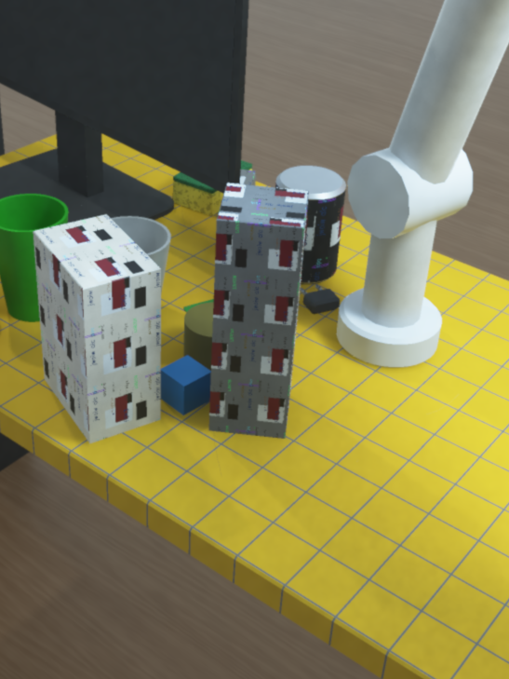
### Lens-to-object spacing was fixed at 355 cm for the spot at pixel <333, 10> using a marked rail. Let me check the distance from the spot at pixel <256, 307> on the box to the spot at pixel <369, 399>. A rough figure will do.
15 cm

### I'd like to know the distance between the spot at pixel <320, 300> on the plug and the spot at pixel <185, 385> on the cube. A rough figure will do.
17 cm

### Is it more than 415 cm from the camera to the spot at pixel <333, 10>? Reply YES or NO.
NO

